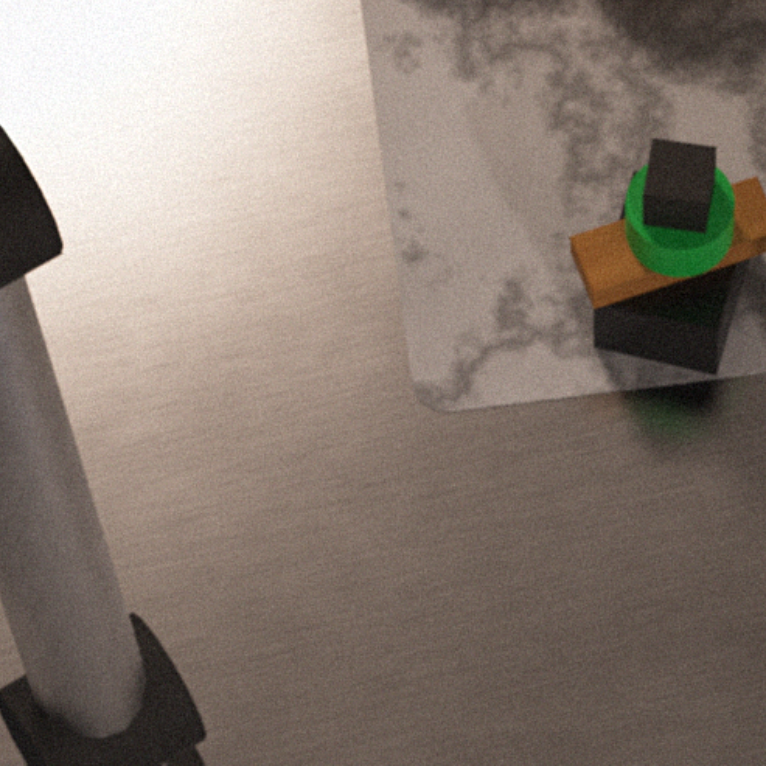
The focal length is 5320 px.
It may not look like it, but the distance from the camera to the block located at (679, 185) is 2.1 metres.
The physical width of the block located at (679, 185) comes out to 0.03 metres.
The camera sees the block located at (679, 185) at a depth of 2.1 metres.
